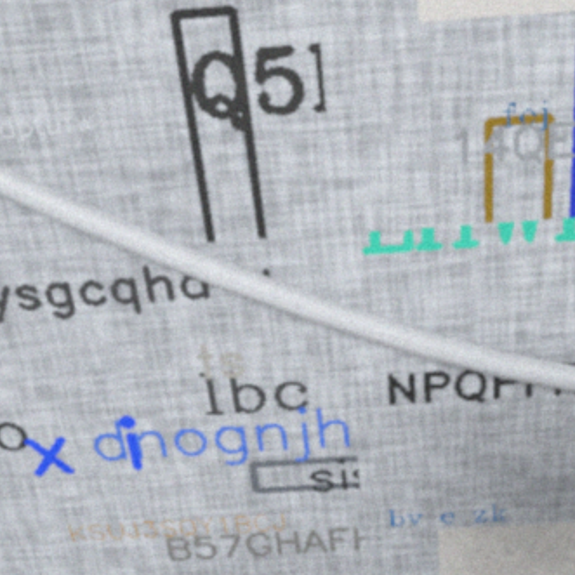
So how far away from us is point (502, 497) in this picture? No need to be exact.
11 inches
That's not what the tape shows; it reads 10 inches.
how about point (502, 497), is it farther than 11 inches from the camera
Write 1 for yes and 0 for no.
0
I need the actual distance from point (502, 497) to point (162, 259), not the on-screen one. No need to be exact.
4 inches
